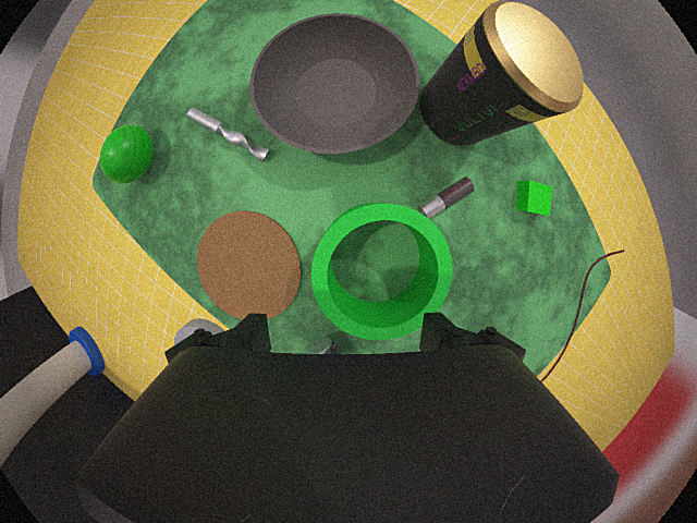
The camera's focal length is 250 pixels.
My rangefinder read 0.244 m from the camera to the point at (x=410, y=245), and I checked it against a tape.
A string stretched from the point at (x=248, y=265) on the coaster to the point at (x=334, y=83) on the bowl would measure 0.2 m.
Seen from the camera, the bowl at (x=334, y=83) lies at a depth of 0.199 m.
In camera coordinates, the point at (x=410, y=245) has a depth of 0.244 m.
